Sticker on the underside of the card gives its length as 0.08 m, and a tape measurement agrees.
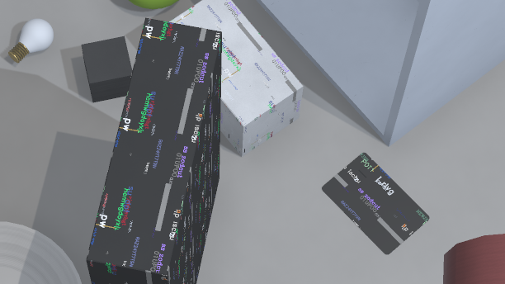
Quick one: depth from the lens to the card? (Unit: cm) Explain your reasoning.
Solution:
Actual span = 8.0 cm (as stated)
Edges: (342, 170), (408, 236)
Apparent span = √((408 - 342)² + (236 - 170)²) = 93 px
Focal length ≈ 1490 px
Depth = focal length × actual span / apparent span = 1490 × 8.0 / 93 = 128.2 cm
